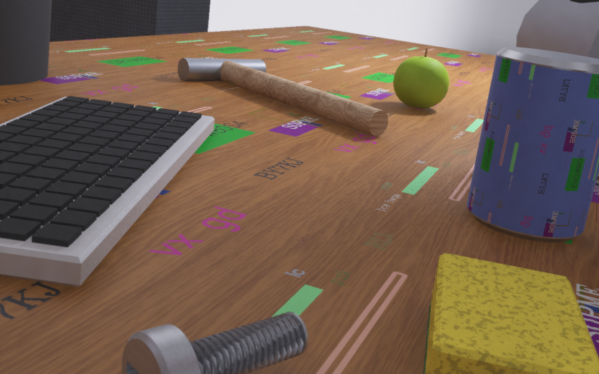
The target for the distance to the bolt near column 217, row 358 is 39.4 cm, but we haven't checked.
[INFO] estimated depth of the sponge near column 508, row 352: 22.8 cm
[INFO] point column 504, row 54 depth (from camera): 41.2 cm
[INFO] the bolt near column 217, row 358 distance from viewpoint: 22.1 cm
